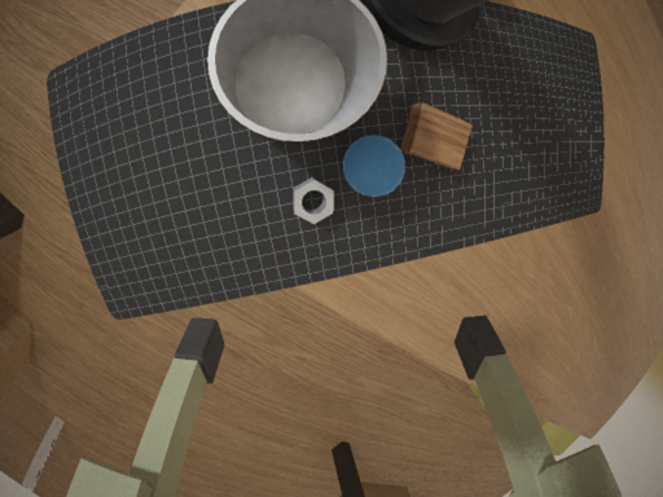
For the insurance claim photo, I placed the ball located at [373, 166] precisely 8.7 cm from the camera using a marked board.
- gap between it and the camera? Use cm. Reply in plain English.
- No need to estimate: it's 8.7 cm.
